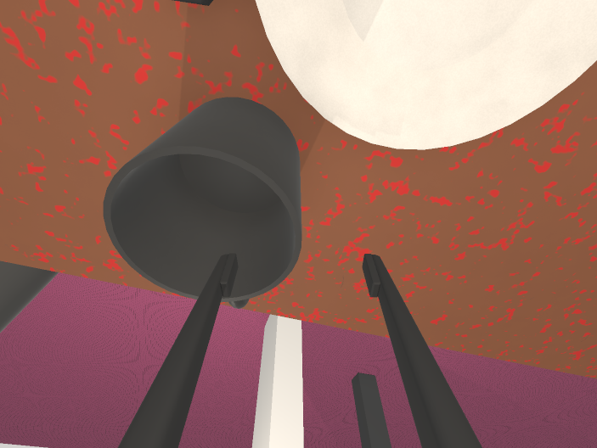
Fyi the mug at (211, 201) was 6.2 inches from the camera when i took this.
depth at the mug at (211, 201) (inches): 6.2
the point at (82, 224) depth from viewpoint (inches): 6.7
